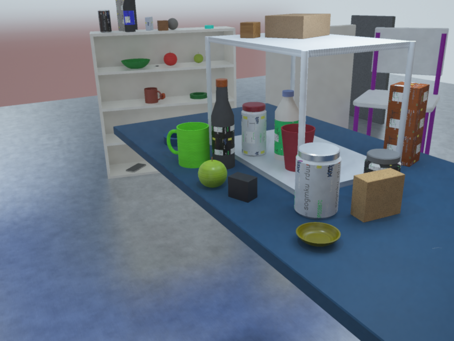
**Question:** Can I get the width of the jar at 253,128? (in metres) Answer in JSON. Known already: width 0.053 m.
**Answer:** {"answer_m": 0.053}

